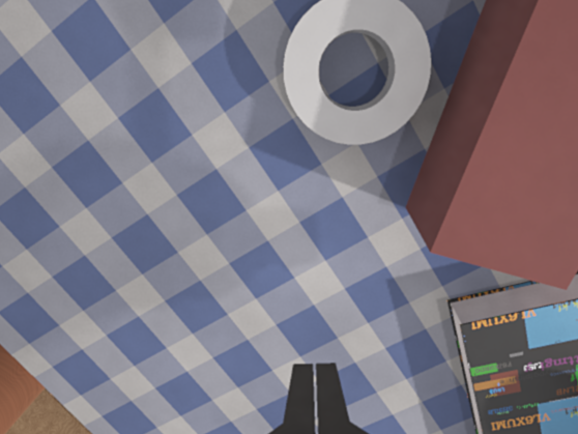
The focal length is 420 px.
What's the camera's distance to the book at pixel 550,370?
Roughly 0.21 m.
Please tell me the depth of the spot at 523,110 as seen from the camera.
Roughly 0.141 m.
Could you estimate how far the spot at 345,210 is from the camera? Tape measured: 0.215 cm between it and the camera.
It looks closer to 0.215 m, so I'd double-check that 0.215 cm.
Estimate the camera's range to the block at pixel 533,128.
Roughly 0.142 m.
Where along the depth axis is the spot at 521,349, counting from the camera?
Roughly 0.207 m.
